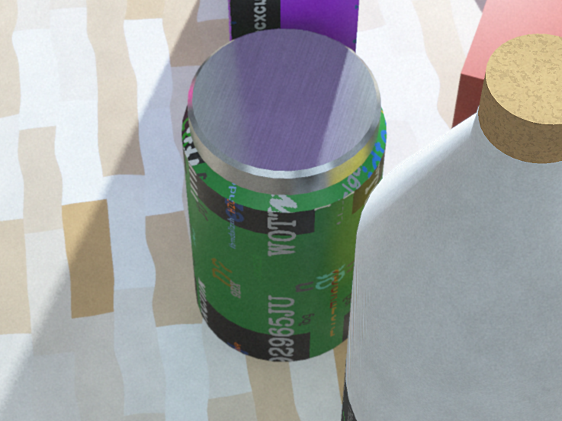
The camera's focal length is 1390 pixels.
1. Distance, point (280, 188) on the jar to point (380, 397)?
About 13.2 cm
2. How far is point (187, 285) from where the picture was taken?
About 68.1 cm
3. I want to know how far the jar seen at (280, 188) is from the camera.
About 54.4 cm
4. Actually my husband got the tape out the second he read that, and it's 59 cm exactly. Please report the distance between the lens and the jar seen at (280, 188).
59 cm
